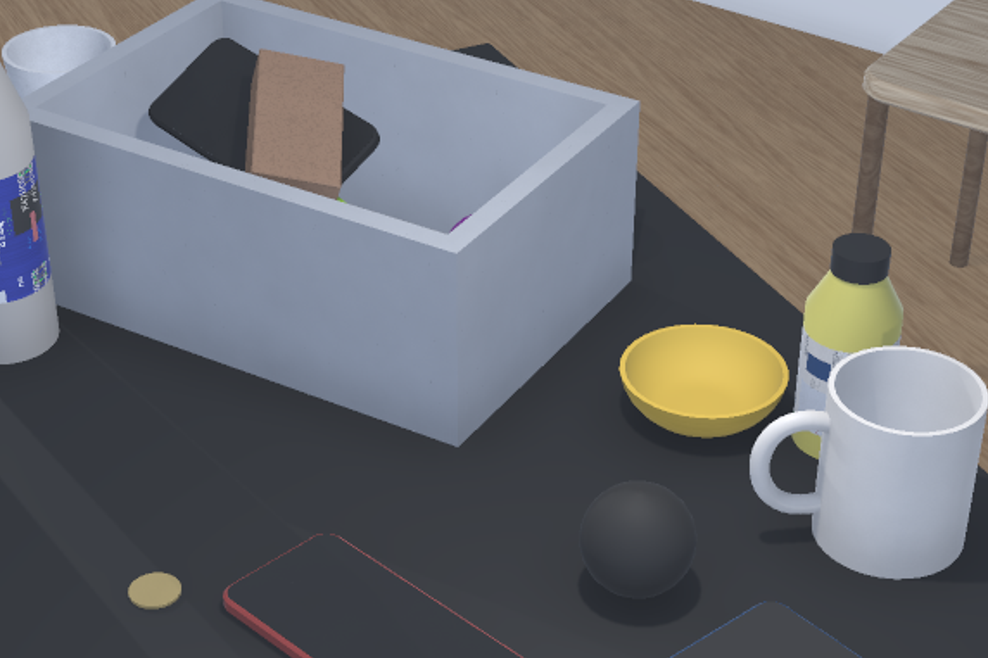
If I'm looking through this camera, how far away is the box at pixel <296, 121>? ~114.4cm
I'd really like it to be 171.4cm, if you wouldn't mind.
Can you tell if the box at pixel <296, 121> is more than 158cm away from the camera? no
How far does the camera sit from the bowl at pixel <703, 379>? ~114.7cm
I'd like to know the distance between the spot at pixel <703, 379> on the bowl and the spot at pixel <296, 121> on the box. ~26.9cm
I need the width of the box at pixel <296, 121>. ~5.1cm
